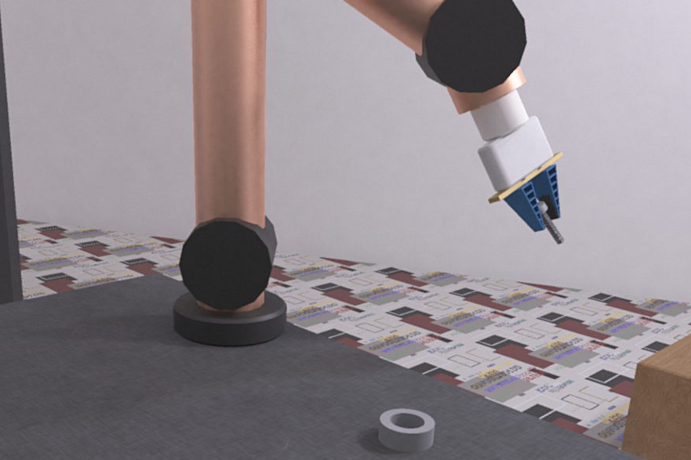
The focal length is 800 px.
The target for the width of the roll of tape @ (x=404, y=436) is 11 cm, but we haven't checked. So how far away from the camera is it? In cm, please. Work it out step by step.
True size: about 4.9 cm
Edge pixels: (379, 430), (434, 430)
Size in the image = 434 - 379 = 55 px
Depth = focal length * true size / size in the image = 800 * 4.9 / 55 = 71.3 cm
